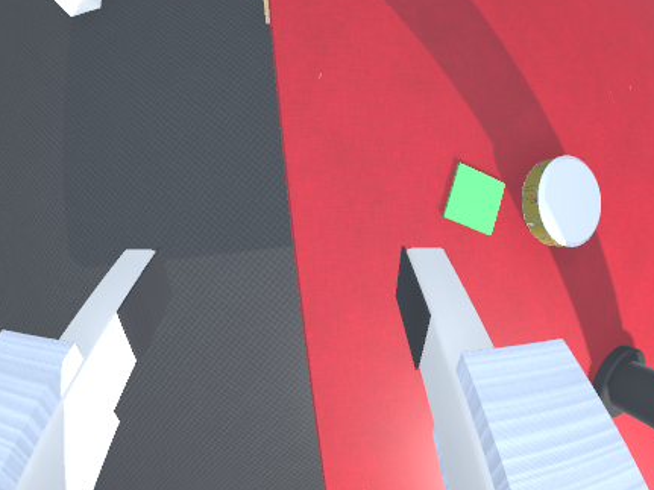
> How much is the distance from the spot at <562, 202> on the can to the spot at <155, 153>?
My estimate is 93.9 cm.
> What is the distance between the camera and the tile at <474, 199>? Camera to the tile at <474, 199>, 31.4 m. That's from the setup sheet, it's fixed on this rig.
About 31.4 cm, going by the photo. Is 31.4 m a typo?
